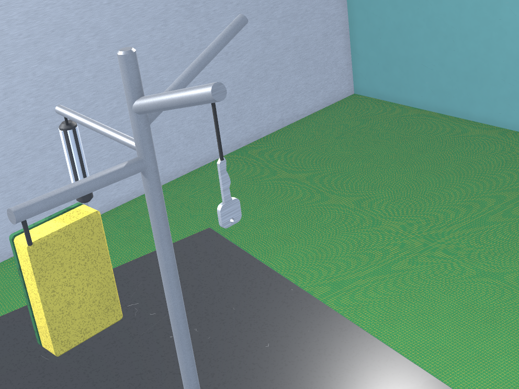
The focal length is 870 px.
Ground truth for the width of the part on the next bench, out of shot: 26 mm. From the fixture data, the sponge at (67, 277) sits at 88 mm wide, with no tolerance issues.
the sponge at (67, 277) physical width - 88 mm
